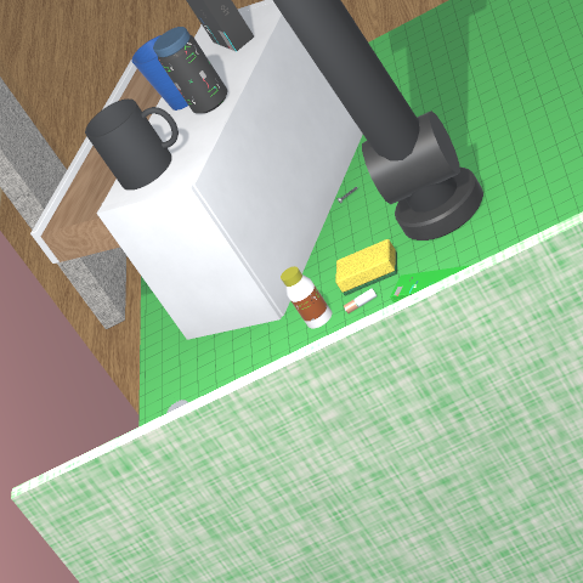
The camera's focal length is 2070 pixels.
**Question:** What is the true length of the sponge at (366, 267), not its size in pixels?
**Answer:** 0.1 m.

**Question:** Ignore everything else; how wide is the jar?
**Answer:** 0.06 m.

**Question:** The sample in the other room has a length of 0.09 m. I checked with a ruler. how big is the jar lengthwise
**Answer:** 0.14 m.

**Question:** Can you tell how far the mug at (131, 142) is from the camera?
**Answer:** 3.06 m.

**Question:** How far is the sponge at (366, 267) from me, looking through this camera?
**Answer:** 3.06 m.

